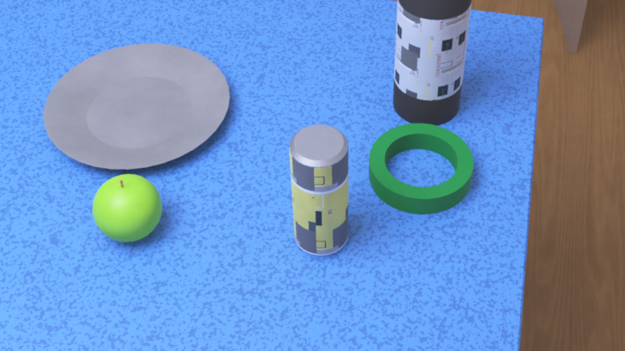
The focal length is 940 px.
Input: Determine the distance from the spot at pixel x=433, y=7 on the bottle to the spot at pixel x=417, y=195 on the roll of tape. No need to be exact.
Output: 19 centimeters
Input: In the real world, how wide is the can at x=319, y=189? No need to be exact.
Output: 5 centimeters
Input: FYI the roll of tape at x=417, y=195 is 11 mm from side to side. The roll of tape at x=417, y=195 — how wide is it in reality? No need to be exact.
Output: That 11 mm doesn't fit this picture. I'd estimate 11 centimeters.
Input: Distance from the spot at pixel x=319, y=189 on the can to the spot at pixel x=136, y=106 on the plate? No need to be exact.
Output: 32 centimeters
